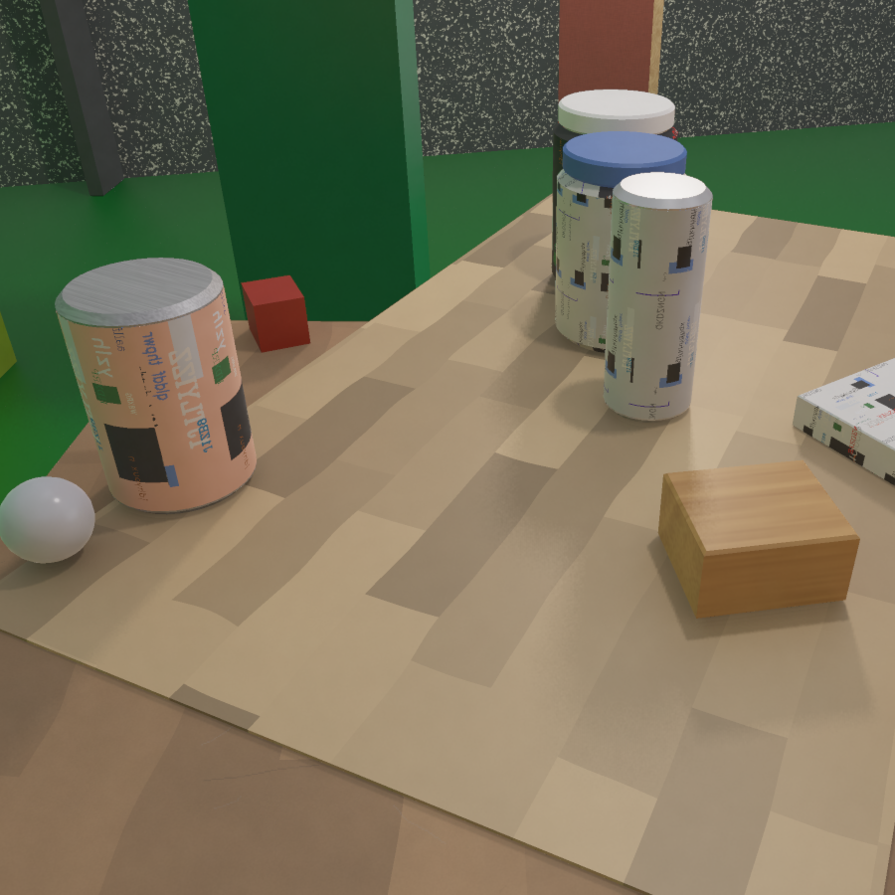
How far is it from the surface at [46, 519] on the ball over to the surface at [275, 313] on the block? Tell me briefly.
~236 mm

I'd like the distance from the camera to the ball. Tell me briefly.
420 mm from the camera.

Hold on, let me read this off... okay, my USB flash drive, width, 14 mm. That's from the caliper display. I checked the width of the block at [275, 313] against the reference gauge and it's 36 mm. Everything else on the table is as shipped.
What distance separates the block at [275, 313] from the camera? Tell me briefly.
619 mm.

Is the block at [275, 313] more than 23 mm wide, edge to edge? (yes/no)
Yes

